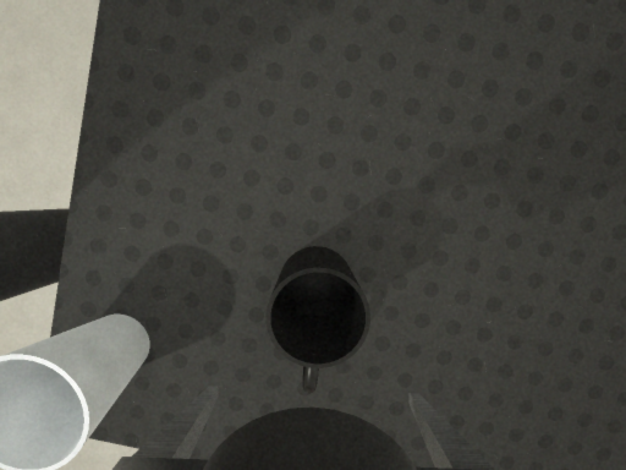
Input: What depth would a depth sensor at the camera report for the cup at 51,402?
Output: Roughly 24 centimetres.
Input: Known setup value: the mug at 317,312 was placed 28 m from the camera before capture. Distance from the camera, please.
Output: That 28 m doesn't fit this picture. I'd estimate 28.2 centimetres.
